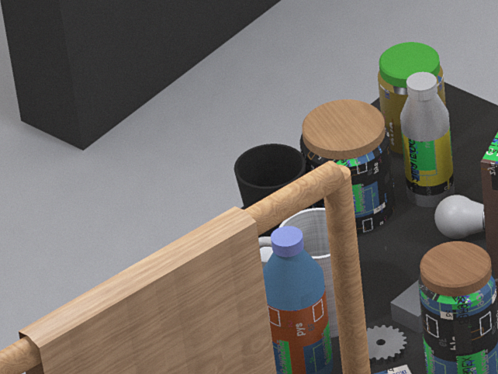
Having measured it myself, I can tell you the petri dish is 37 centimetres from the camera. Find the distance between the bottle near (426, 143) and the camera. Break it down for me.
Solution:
Actual span ≈ 4.7 cm
Opposite edges: (403, 141), (450, 137)
Span in pixels = √((450 - 403)² + (141 - 137)²) = 47 px
Focal length ≈ 3740 px
Distance = focal length · actual span / span in pixels = 3740 · 4.7 / 47 = 374.0 cm
